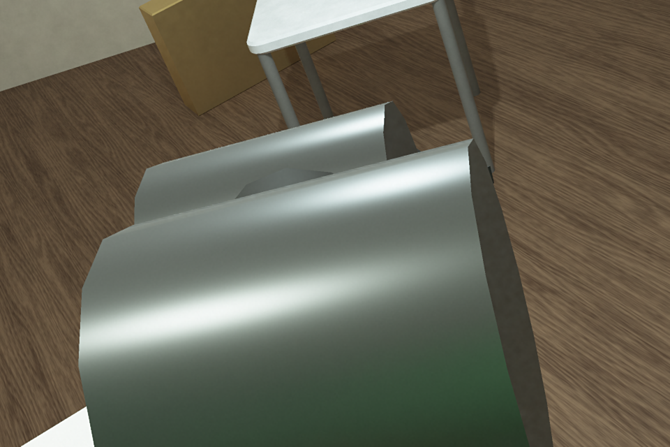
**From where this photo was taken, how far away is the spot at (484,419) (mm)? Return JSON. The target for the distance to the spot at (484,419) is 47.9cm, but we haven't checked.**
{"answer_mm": 214}

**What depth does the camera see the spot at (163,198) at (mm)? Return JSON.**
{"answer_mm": 368}

